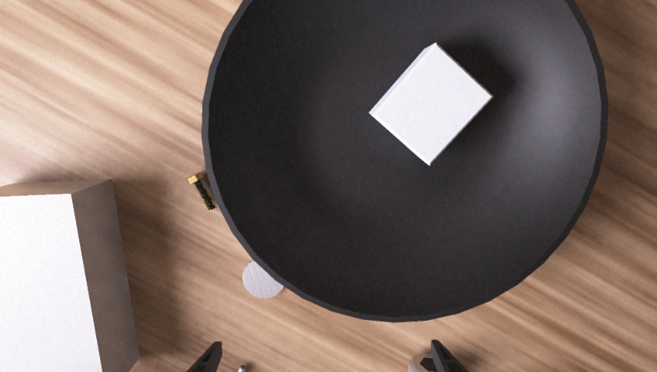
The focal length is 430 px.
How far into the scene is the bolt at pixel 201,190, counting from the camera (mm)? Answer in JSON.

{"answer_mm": 227}

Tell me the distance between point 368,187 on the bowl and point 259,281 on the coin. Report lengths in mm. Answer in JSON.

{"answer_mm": 80}

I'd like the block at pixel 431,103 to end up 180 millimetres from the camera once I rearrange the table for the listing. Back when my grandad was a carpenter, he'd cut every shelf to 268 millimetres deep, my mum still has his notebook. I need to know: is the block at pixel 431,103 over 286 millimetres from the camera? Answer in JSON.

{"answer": false}

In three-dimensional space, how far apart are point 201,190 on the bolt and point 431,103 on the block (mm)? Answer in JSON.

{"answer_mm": 124}

